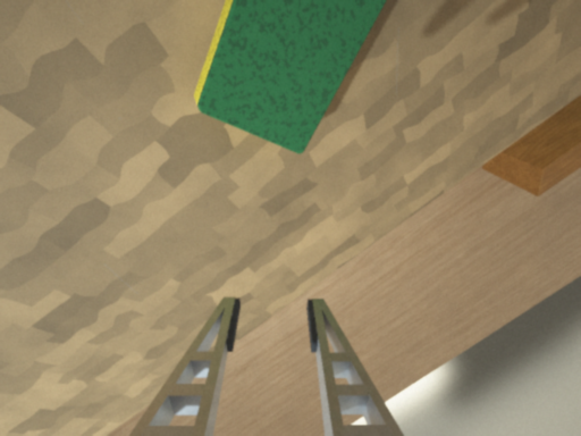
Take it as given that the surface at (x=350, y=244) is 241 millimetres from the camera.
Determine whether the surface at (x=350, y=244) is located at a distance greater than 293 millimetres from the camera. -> No.
